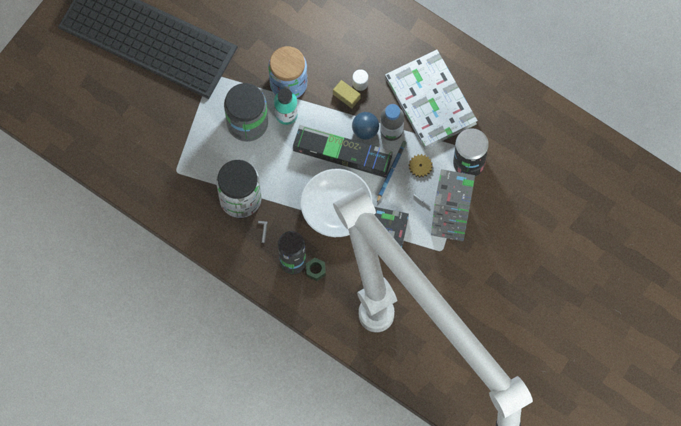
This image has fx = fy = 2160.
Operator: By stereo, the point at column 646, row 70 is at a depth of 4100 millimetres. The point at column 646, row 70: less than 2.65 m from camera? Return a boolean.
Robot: false
